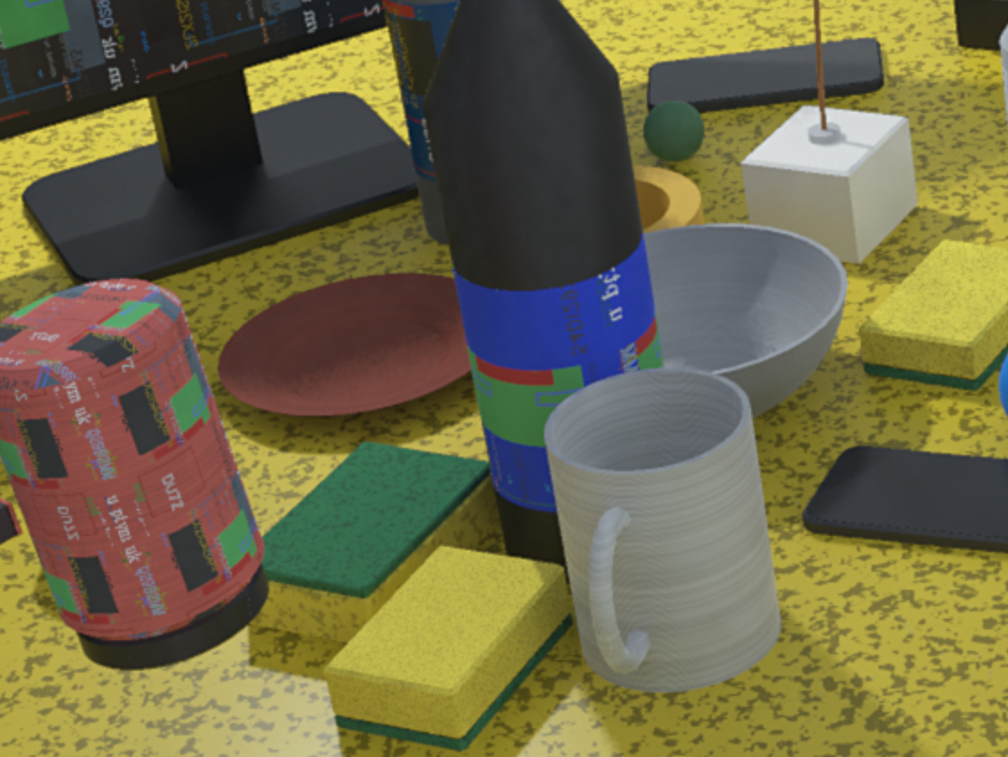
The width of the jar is 0.09 m.
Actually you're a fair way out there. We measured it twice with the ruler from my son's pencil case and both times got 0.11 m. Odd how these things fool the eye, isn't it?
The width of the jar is 0.11 m.
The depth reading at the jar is 1.62 m.
